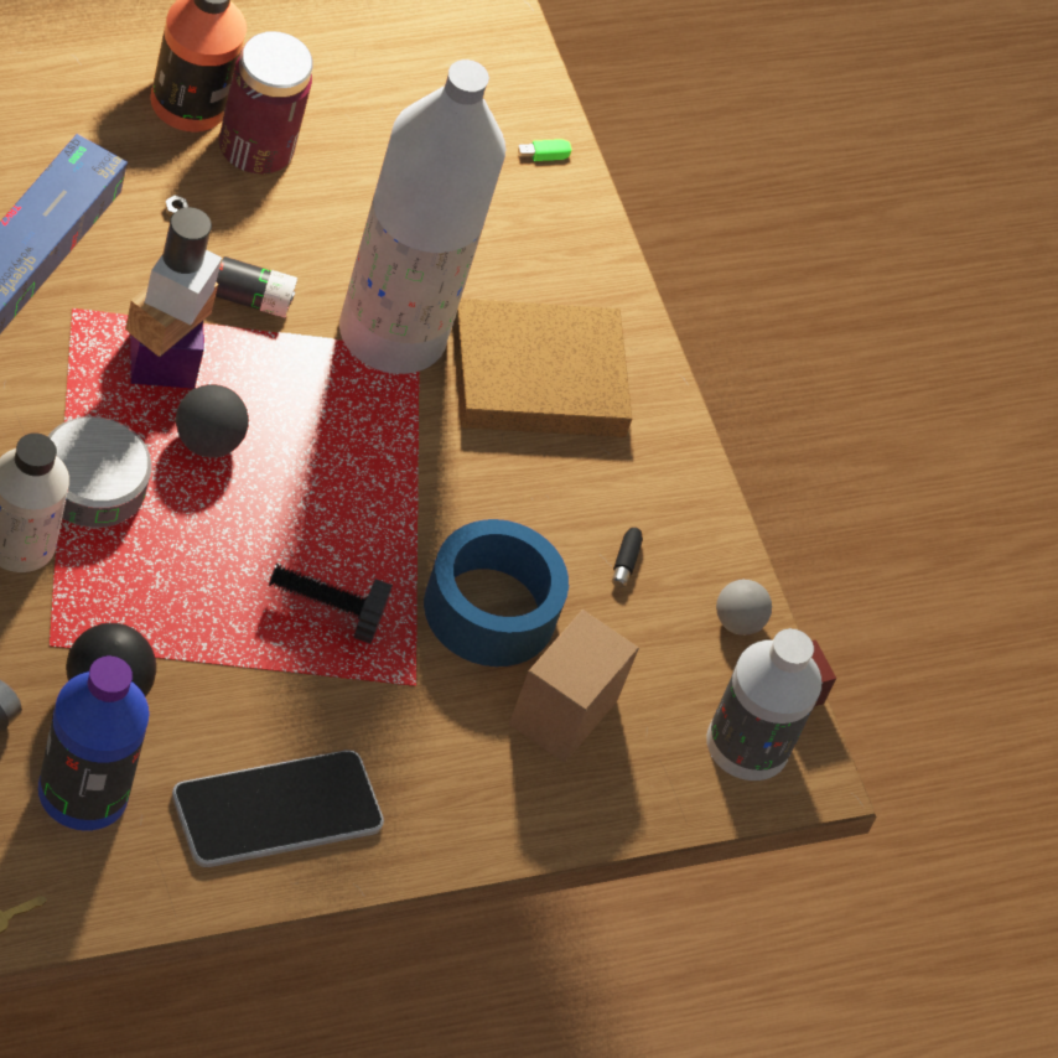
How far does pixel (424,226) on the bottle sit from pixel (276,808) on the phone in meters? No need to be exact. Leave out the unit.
0.5
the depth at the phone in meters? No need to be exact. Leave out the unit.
3.2
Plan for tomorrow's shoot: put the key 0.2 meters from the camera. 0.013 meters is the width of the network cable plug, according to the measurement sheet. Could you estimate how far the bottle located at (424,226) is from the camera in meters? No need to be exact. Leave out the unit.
3.3
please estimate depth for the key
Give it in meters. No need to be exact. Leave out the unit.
3.1
